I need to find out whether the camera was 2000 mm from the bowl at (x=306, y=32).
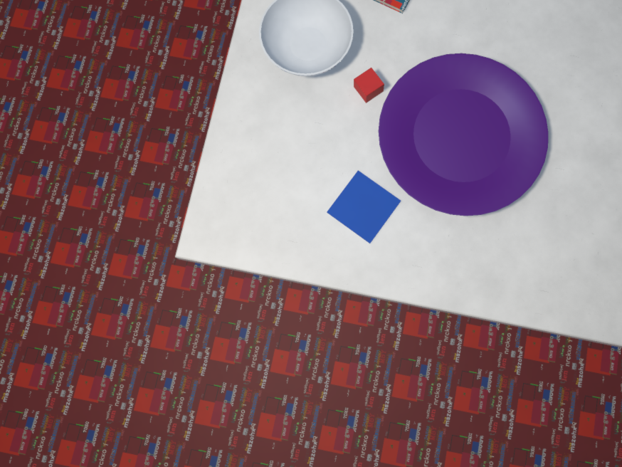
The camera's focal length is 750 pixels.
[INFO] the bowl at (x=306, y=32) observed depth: 1250 mm.
